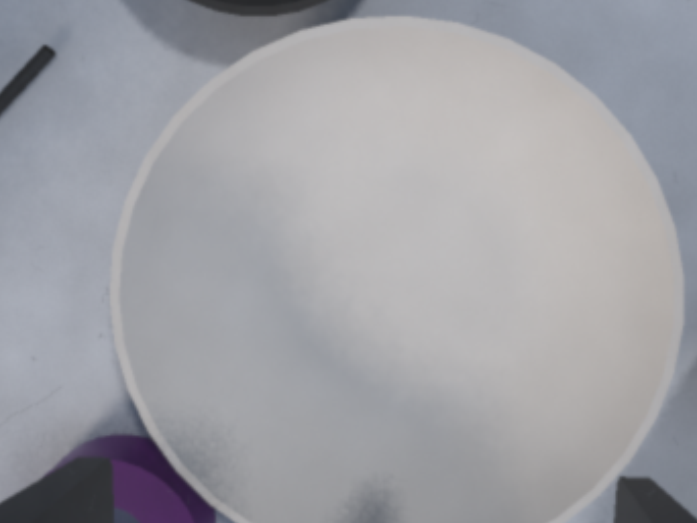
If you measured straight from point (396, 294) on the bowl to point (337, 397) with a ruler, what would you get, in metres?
0.044
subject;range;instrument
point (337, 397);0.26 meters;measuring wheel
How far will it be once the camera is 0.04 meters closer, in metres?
0.22
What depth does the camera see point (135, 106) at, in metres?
0.25
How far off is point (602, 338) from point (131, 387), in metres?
0.151
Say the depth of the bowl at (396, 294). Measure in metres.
0.249
